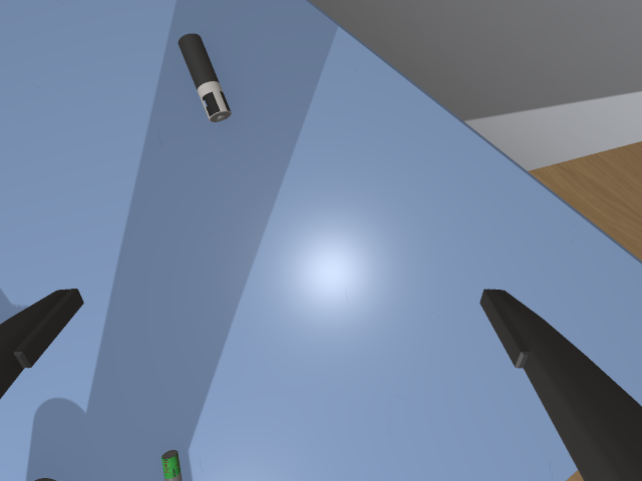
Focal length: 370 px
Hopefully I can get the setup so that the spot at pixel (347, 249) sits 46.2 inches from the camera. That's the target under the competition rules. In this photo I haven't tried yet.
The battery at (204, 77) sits 8.6 inches from the camera.
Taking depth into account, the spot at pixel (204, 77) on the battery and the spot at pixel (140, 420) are 9.2 inches apart.
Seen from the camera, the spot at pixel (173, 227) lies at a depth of 9.6 inches.
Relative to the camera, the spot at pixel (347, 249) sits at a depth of 8.9 inches.
